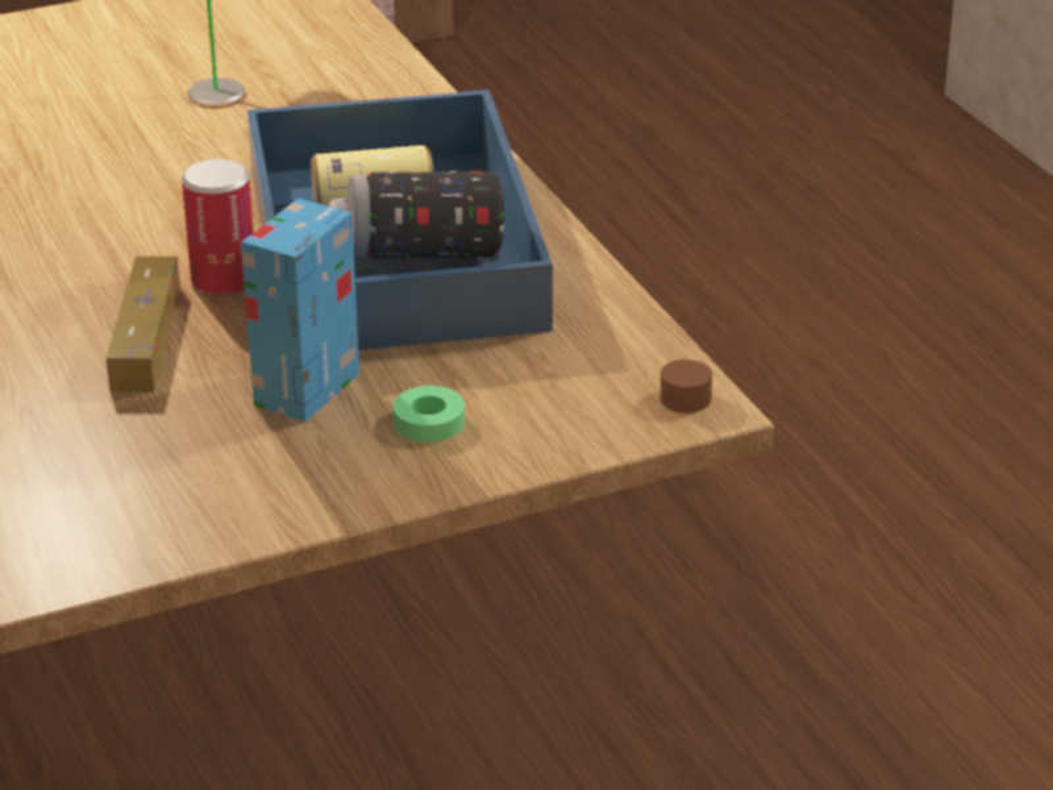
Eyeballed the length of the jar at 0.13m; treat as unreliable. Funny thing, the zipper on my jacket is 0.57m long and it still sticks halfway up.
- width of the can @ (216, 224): 0.06m
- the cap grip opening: 0.05m
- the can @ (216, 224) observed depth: 2.41m
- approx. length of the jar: 0.14m
